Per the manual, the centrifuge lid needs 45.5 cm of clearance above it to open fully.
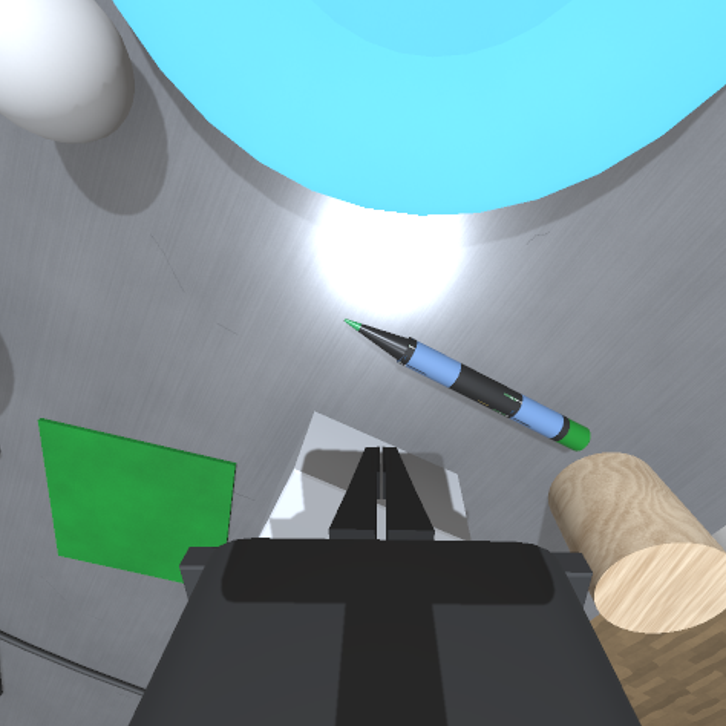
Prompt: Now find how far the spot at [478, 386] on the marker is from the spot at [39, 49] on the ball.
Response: 16.9 cm

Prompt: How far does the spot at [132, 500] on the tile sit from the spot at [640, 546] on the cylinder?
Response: 23.8 cm

